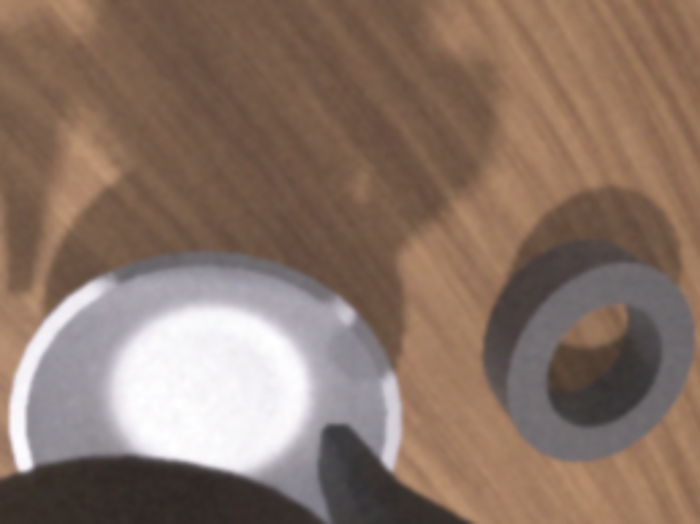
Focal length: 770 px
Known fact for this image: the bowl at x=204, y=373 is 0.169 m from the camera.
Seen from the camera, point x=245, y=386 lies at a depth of 0.172 m.
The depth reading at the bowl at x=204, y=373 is 0.169 m.
